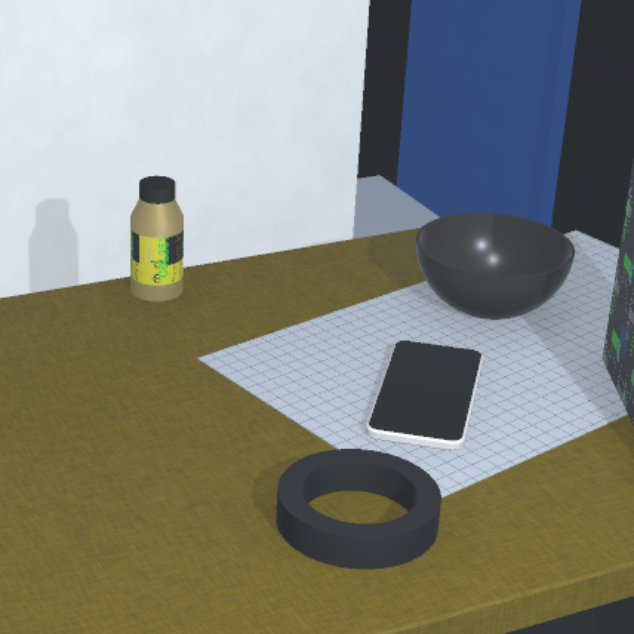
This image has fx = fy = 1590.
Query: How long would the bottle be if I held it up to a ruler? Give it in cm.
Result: 10.4 centimetres
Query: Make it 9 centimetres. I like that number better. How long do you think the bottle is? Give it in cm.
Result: 10.4 centimetres
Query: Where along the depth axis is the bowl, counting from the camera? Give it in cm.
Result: 139.5 centimetres
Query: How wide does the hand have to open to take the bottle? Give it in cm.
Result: 4.3 centimetres
